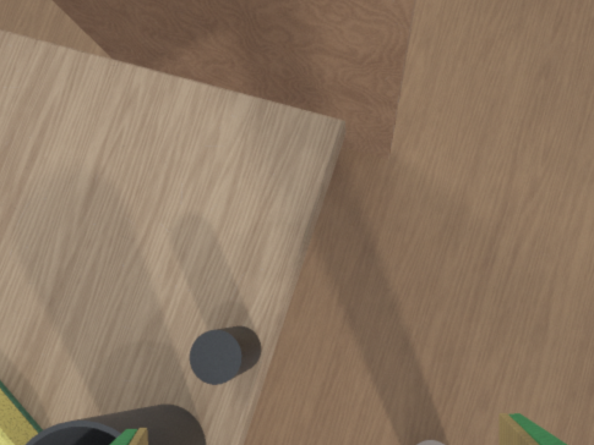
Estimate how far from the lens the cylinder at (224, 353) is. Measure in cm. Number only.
30.4
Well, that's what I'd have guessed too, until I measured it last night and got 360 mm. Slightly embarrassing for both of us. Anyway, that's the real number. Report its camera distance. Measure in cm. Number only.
36
